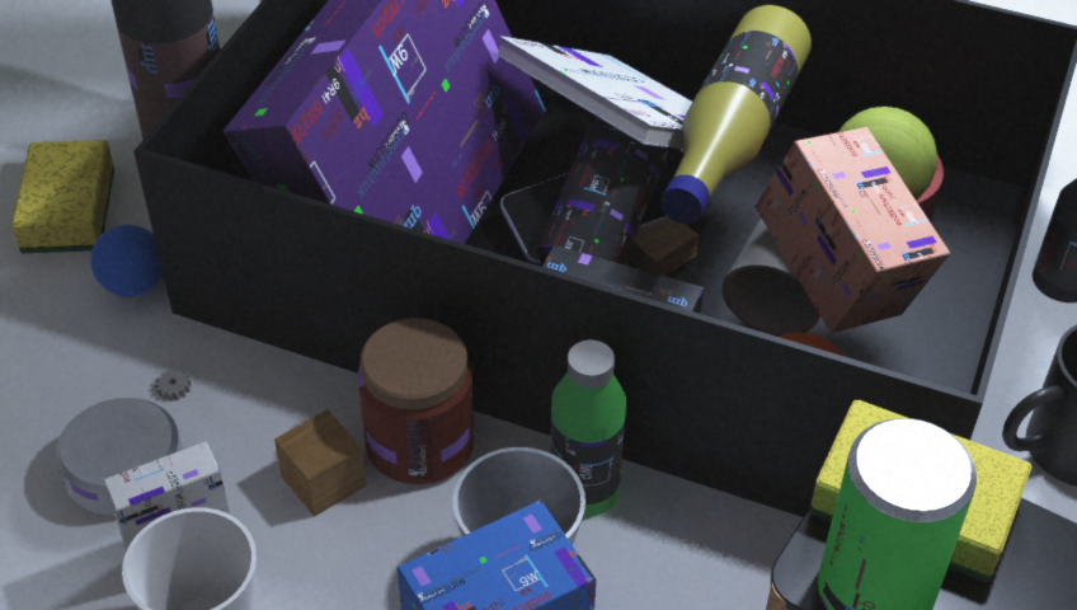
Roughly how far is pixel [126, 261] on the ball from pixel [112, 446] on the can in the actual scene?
16.9 cm
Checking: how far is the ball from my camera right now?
122.4 cm
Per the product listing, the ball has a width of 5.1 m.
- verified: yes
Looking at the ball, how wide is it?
5.1 m can't be right. It looks like about 5.1 cm.
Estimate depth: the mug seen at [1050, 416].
112.7 cm
